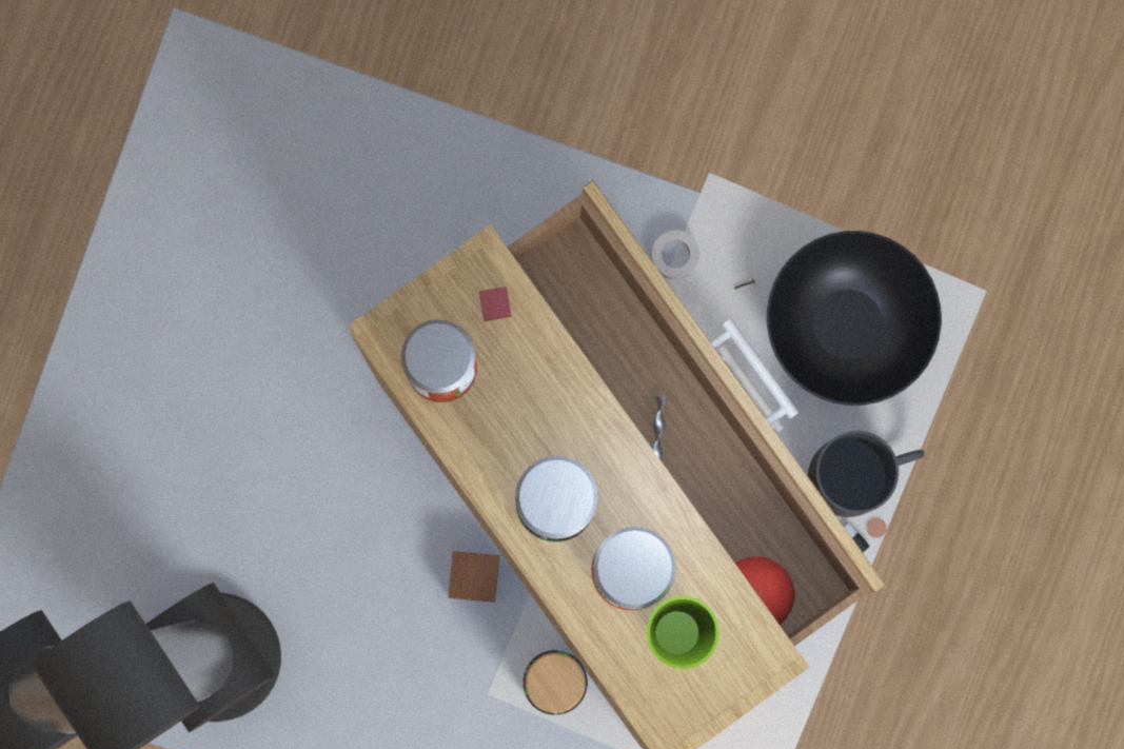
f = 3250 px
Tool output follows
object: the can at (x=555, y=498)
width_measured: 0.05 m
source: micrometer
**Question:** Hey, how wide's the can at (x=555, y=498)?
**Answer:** 0.05 m.

